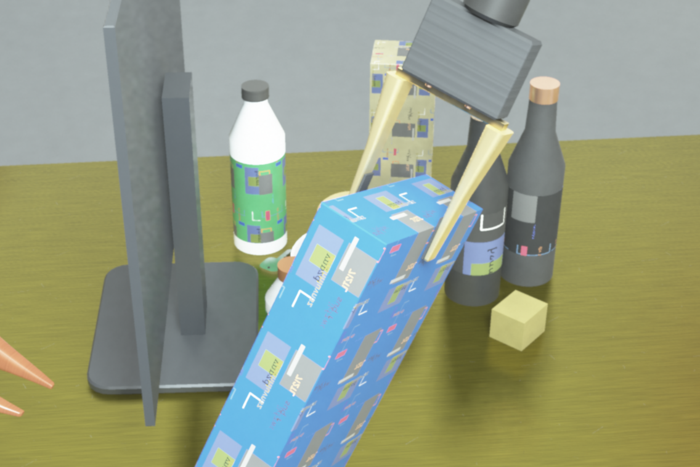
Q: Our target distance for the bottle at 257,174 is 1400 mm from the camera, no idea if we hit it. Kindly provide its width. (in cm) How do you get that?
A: Depth ≈ 139.2 cm
Edges: (230, 168), (284, 166)
Size in the image = √((284 − 230)² + (168 − 166)²) = 54 px
Focal length ≈ 1260 px
True size = depth × size in the image / focal length = 139.2 × 54 / 1260 = 6.0 cm
